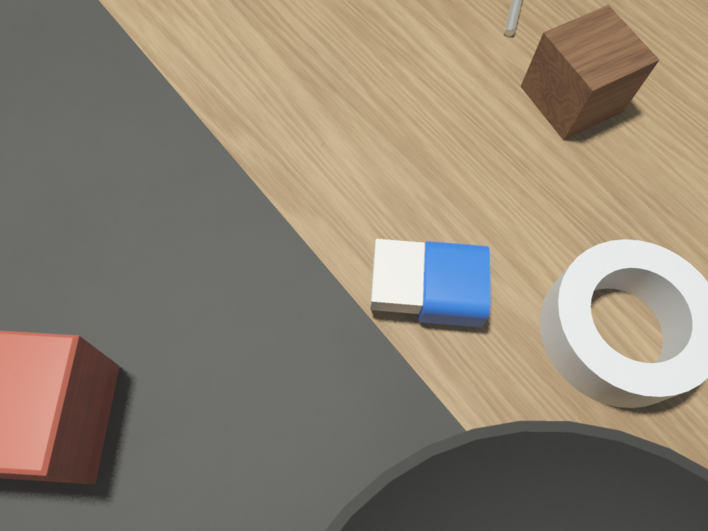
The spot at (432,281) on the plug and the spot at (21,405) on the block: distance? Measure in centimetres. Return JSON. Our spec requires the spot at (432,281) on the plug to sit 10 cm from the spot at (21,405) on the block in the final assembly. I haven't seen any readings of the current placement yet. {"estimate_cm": 12.5}
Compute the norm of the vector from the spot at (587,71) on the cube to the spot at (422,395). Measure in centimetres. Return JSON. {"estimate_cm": 12.9}
